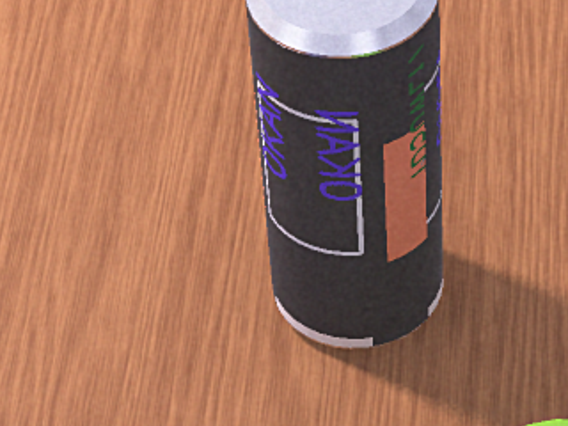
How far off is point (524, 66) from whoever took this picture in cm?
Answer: 82.7 centimetres
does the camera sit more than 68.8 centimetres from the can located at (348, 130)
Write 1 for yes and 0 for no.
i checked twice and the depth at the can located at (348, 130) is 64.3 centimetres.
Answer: 0
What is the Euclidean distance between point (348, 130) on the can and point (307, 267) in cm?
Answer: 6.1 centimetres
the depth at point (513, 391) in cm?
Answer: 70.4 centimetres
